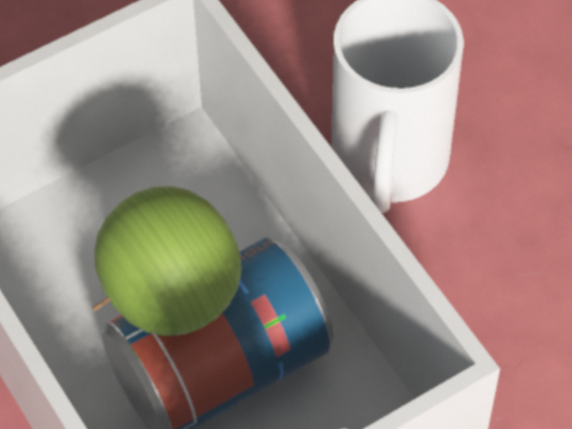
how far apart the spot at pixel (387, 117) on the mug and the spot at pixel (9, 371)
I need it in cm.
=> Approx. 25.1 cm
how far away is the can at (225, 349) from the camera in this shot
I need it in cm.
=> Approx. 99.8 cm
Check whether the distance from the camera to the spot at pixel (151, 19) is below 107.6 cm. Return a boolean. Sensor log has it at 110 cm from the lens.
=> False
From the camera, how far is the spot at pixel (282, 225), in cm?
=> Approx. 115.5 cm
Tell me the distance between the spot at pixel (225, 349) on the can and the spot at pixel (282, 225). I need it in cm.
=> Approx. 14.4 cm
